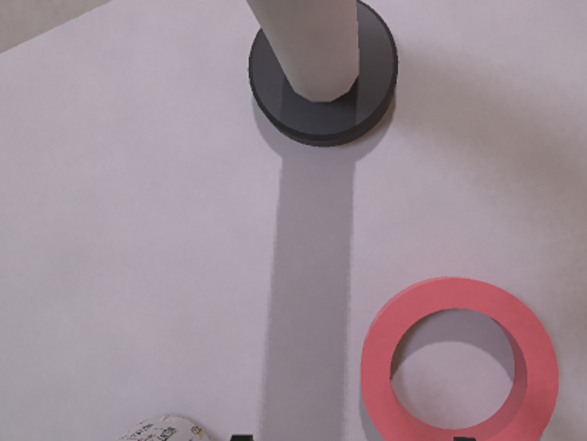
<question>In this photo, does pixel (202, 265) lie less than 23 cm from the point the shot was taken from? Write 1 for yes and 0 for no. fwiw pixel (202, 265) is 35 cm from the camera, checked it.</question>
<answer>0.</answer>
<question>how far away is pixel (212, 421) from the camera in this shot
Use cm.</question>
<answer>~34 cm.</answer>
